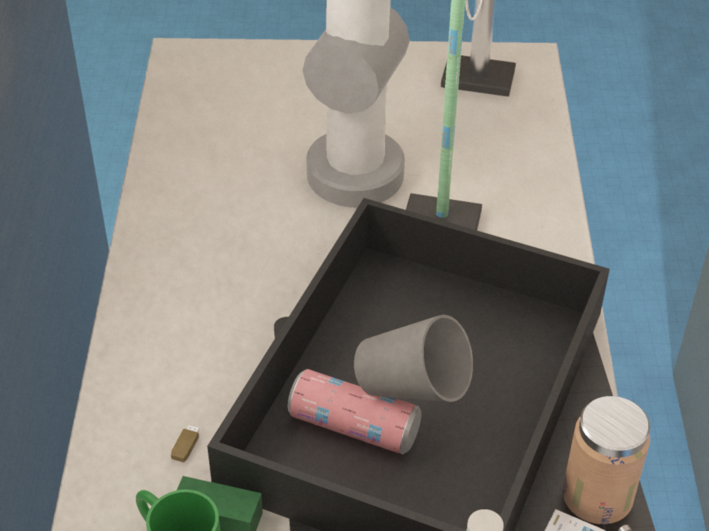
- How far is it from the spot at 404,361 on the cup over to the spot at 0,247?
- Just about 0.6 m.
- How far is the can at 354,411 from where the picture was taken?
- It's about 1.3 m away.
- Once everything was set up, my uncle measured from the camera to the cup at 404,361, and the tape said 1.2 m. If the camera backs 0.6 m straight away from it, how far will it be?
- It works out to 1.8 m.
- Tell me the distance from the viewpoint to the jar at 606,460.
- 1.2 m.
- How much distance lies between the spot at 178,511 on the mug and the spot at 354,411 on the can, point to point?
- It comes to 0.2 m.
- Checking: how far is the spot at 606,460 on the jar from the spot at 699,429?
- 1 m
